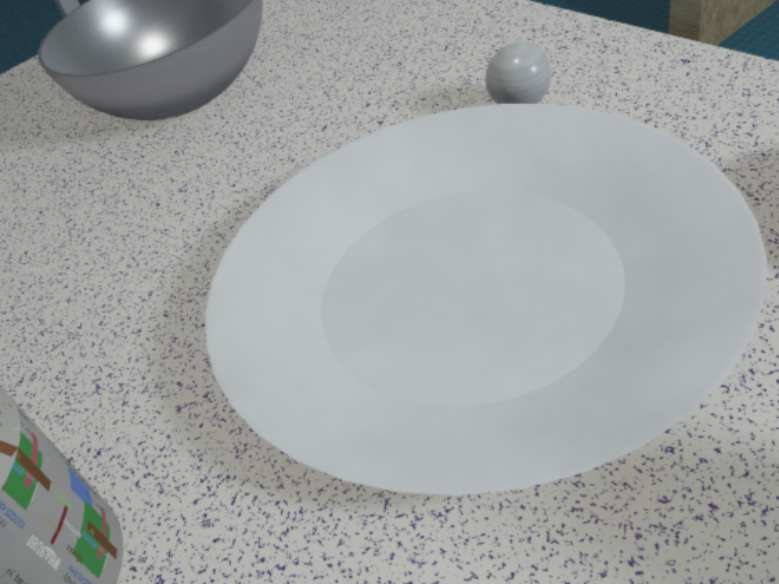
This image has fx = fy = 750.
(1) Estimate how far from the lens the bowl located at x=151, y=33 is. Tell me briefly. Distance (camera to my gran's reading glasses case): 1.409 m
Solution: 0.635 m.
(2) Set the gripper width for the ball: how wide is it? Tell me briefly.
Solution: Close to 0.038 m.
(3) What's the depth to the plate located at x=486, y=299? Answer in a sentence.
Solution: Its depth is about 0.361 m.
